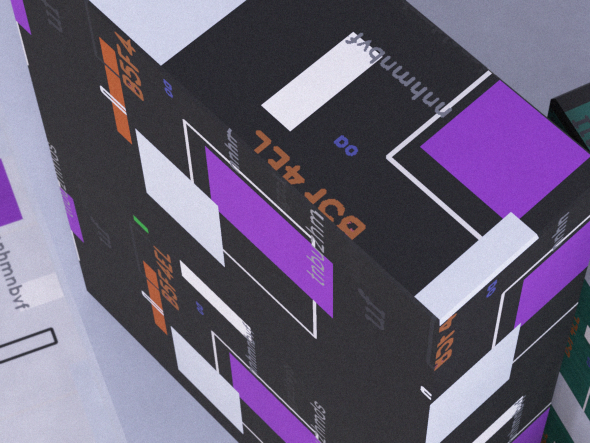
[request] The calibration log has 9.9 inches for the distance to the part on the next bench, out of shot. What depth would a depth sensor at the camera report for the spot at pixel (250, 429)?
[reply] 22.7 inches
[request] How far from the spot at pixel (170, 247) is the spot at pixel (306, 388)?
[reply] 2.2 inches
